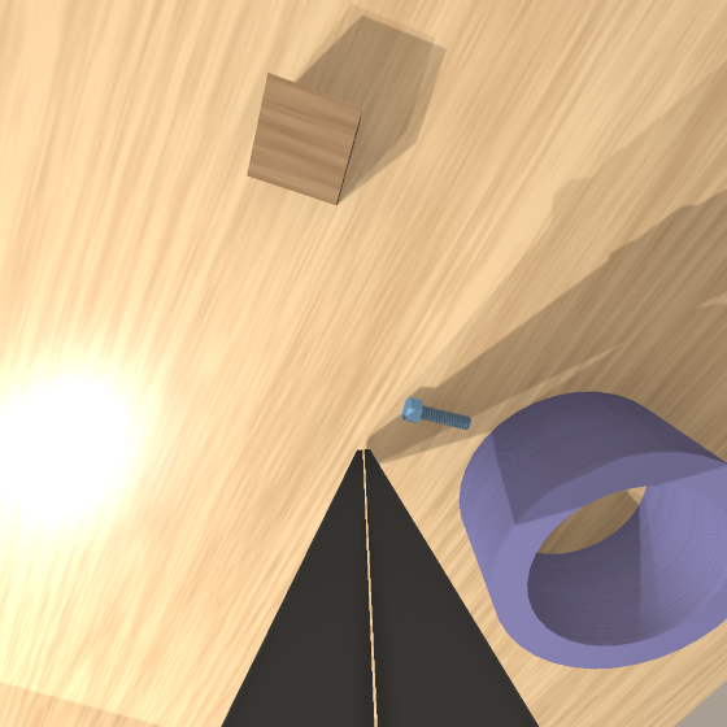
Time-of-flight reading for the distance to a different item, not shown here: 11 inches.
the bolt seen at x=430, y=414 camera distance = 7 inches
